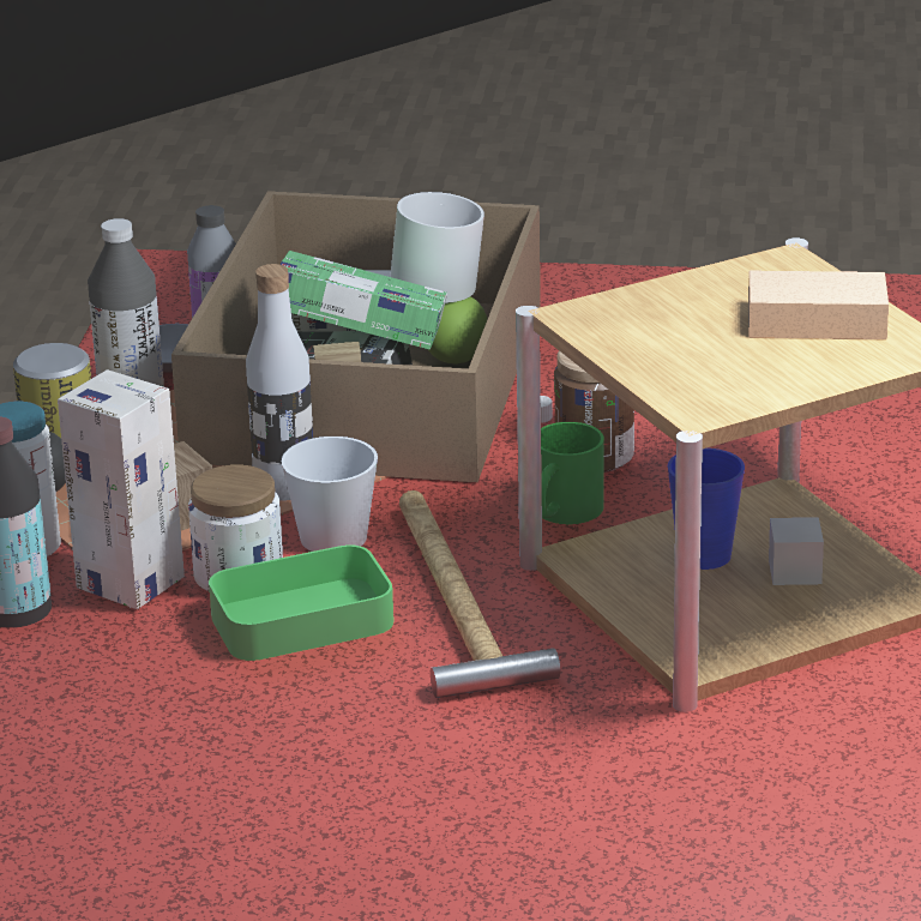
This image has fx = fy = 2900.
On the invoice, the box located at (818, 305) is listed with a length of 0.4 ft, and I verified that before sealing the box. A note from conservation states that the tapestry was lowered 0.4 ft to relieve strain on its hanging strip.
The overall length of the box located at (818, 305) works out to 0.4 ft.
